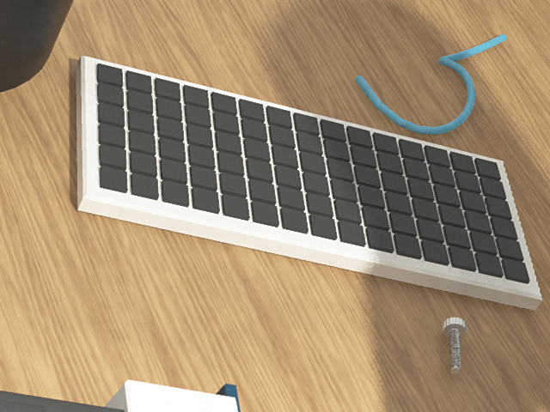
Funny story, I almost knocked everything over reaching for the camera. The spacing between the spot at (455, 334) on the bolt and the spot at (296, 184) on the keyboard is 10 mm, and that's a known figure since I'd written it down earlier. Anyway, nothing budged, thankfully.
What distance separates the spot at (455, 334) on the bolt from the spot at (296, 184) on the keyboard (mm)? I think there's been a mix-up: it looks like 134 mm, not 10 mm.
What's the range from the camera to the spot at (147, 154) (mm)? 994 mm
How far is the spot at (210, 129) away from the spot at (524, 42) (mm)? 353 mm
